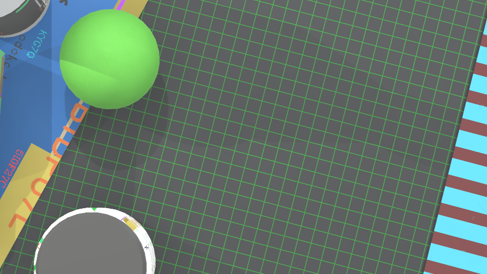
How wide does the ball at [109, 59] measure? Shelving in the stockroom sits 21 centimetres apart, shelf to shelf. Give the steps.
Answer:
Distance: about 114.4 cm
Opposite edges: (59, 59), (159, 59)
Size in pixels = 159 - 59 = 100 px
Focal length: about 1740 px
True size = distance * size in pixels / focal length = 114.4 * 100 / 1740 = 6.6 cm
